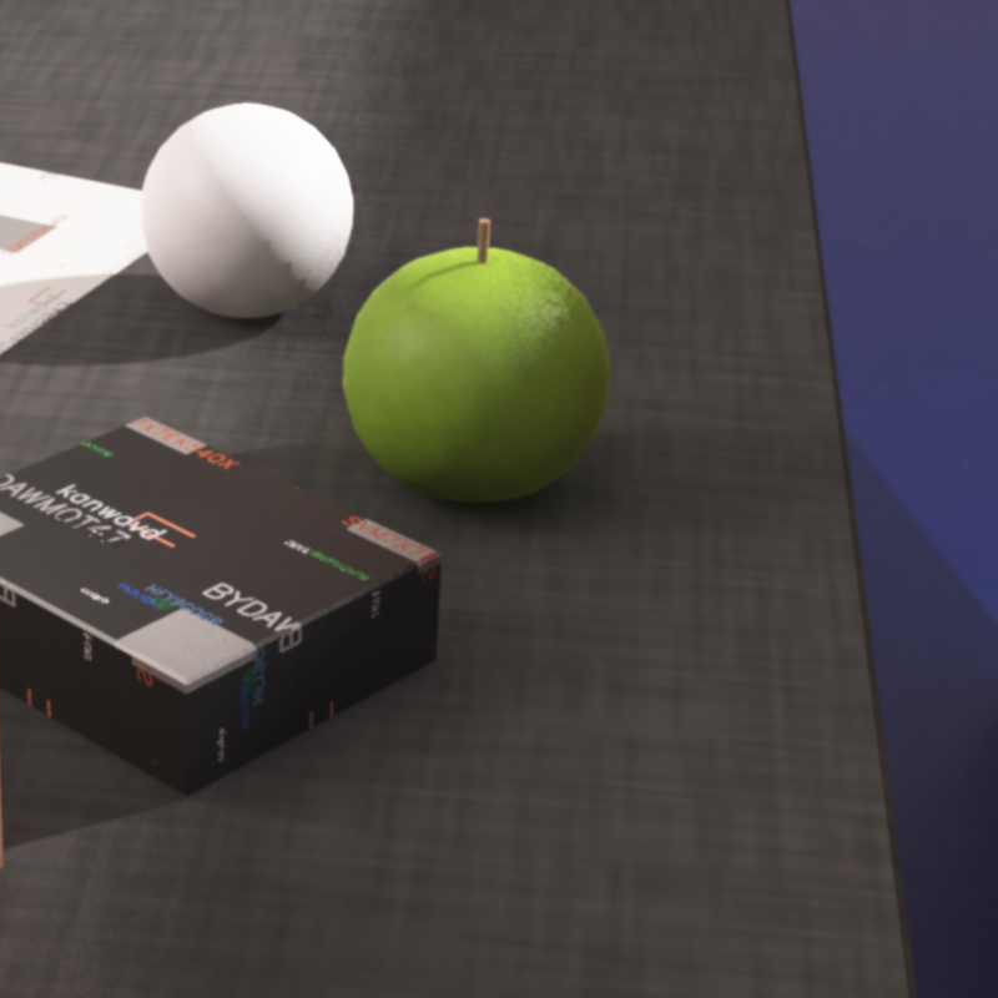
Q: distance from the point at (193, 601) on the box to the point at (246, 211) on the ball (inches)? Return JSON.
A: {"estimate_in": 7.1}
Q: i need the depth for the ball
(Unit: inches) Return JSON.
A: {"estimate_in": 27.4}
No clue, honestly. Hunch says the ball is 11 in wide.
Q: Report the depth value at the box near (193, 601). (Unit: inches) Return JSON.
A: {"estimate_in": 21.3}
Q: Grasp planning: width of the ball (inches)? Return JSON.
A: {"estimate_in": 2.2}
